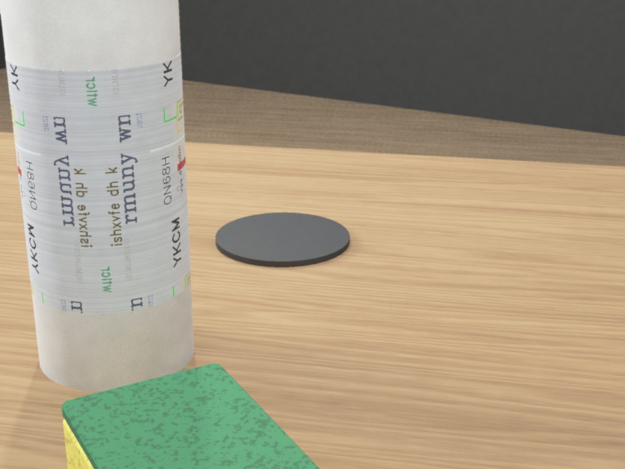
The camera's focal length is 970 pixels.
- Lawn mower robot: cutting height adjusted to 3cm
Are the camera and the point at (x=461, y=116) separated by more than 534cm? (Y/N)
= N
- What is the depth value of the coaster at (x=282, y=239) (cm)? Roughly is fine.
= 62
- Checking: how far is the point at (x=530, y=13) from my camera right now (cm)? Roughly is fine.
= 348
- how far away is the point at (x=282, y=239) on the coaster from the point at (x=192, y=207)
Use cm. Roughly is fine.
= 10
